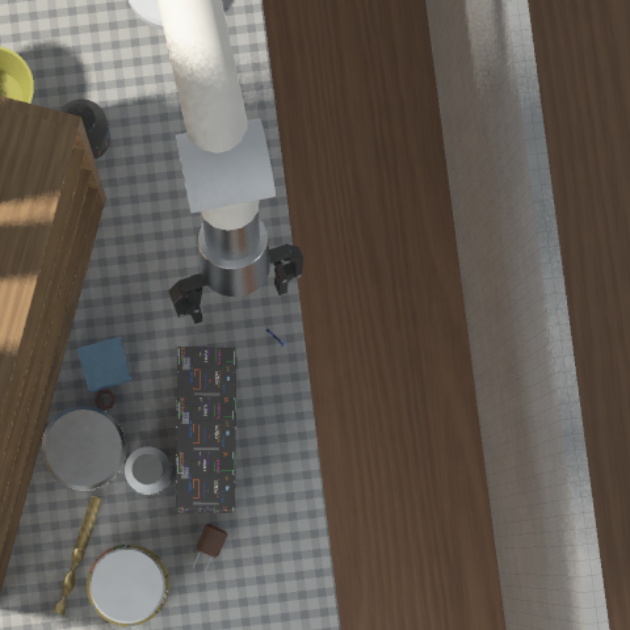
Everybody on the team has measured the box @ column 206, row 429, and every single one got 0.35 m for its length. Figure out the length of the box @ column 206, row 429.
No need to estimate: it's 0.35 m.
